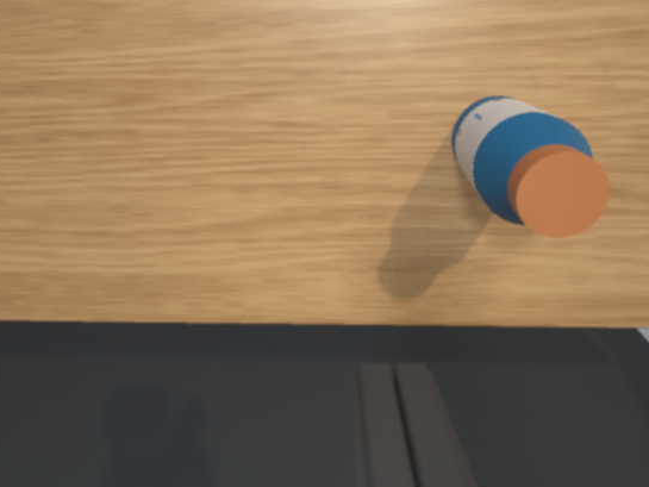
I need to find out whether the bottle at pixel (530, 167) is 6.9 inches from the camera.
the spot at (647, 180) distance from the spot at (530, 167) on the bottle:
5.8 inches
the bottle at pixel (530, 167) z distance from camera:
7 inches
